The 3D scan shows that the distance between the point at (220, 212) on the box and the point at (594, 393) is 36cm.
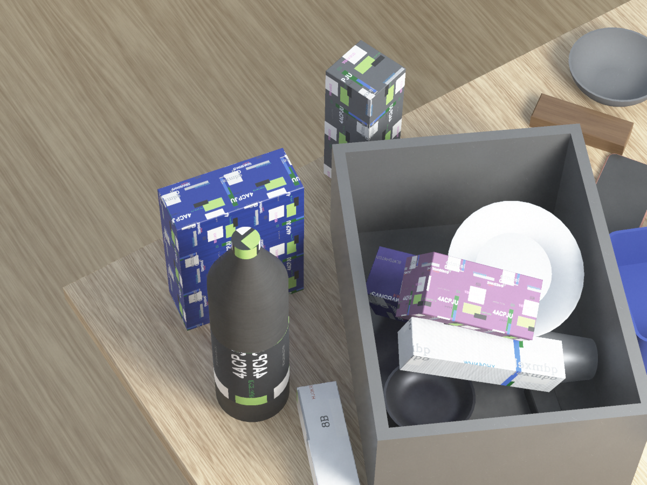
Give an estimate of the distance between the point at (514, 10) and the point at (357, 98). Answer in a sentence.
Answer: It comes to 116cm.
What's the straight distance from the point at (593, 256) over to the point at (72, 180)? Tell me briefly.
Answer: Straight line: 112cm.
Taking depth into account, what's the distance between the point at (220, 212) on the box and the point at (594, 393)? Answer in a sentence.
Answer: That's given as 36cm.
